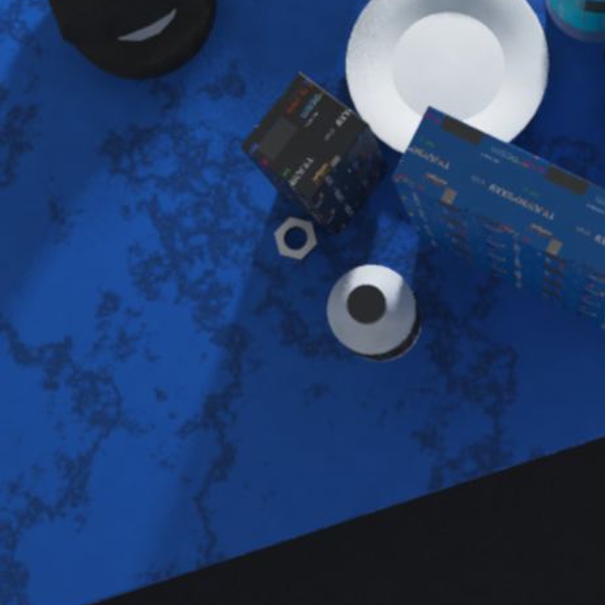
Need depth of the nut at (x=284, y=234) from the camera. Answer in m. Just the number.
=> 1.49
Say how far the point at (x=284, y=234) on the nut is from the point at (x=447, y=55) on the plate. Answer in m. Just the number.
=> 0.21
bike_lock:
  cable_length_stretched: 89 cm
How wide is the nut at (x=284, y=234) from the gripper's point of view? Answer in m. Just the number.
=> 0.04
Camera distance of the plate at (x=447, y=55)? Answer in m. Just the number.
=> 1.53
